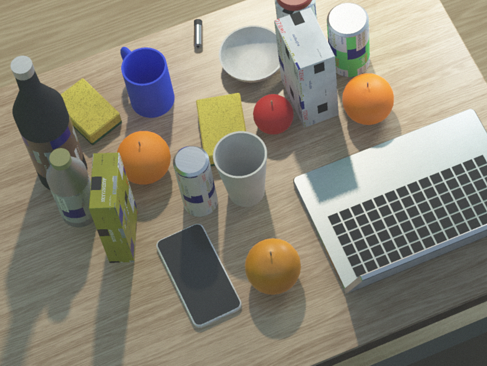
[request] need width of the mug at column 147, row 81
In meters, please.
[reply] My estimate is 0.07 metres.
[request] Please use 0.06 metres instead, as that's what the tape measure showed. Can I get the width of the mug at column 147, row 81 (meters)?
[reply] That's given as 0.06 metres.
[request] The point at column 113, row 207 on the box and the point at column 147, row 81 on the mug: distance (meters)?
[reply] It comes to 0.32 metres.
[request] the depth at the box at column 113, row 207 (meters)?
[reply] It's 1.85 metres away.
